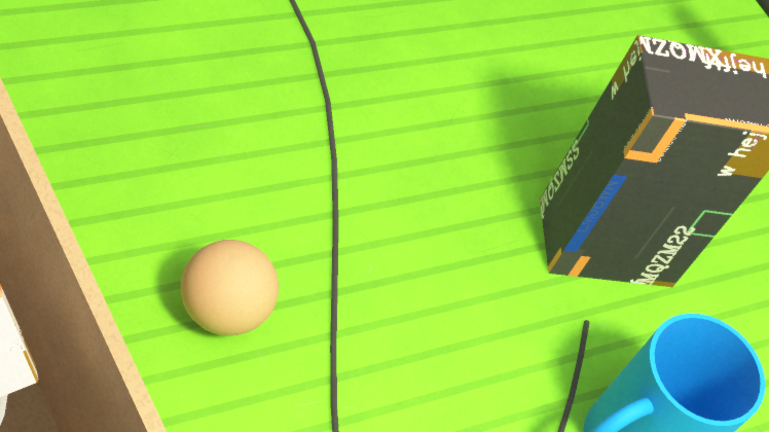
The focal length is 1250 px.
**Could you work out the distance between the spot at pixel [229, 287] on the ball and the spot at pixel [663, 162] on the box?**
Somewhere around 0.268 m.

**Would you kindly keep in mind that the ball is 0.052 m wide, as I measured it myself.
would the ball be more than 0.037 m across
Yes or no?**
Yes.

